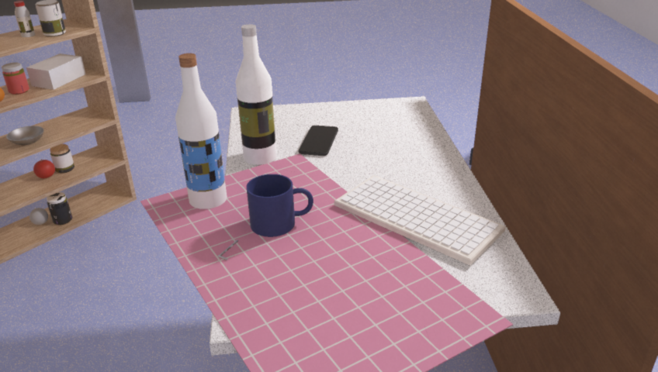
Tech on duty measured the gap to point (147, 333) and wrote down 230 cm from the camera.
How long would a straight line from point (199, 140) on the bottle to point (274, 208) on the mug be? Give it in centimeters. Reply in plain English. I get 24 cm.
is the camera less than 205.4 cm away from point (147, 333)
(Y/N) N
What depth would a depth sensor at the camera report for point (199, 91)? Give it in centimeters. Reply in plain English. Depth: 134.5 cm.
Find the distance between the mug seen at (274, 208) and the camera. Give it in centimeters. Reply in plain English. 132.1 cm from the camera.
